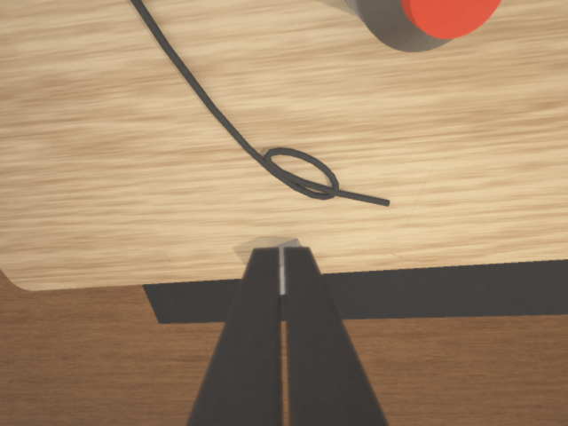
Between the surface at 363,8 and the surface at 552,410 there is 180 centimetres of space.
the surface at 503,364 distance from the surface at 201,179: 136 centimetres
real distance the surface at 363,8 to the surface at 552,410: 180 centimetres
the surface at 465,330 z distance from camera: 111 centimetres
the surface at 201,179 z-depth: 23 centimetres
